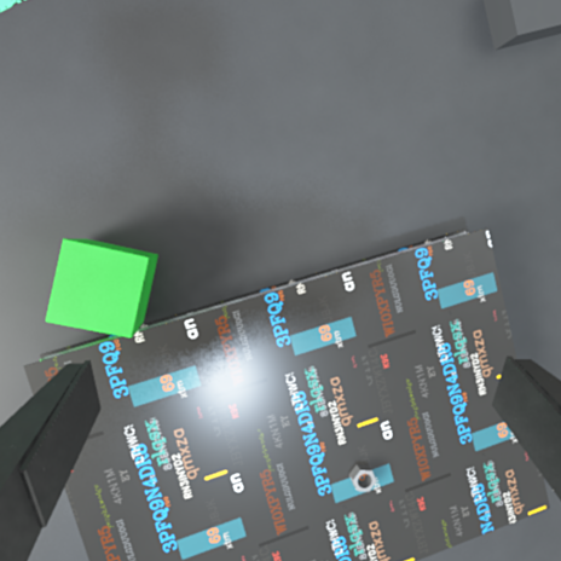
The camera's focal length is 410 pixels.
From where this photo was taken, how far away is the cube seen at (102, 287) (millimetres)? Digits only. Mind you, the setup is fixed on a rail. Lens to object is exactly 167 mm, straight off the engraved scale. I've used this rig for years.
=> 167
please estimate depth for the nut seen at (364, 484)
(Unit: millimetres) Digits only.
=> 213
